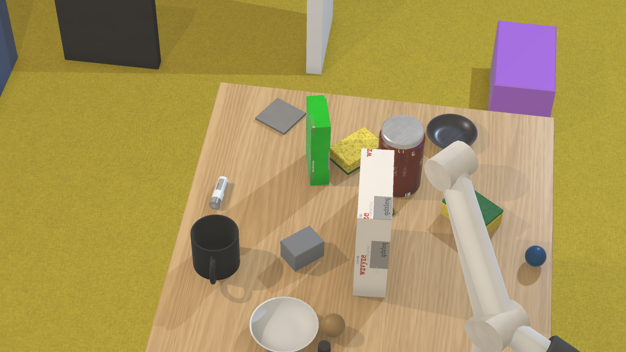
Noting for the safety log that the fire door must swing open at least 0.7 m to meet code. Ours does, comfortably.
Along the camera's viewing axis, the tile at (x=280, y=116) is 2.6 m out.
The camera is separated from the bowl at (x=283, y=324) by 2.2 m.
